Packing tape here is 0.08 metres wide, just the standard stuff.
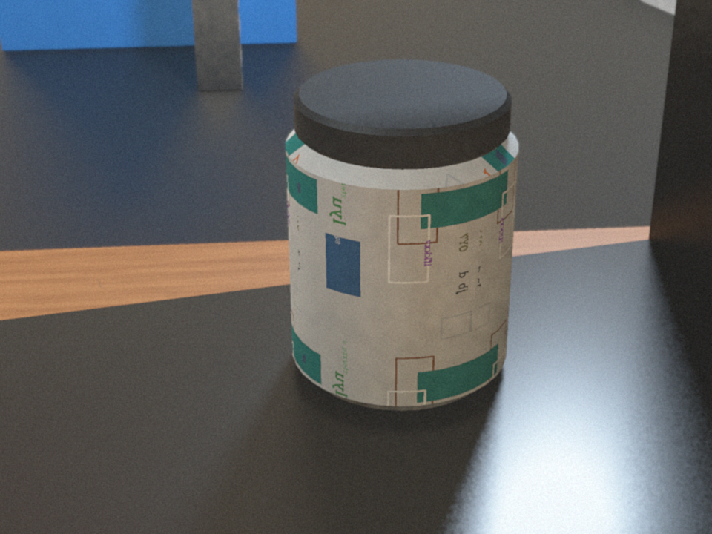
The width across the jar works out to 0.08 metres.
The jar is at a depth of 0.42 metres.
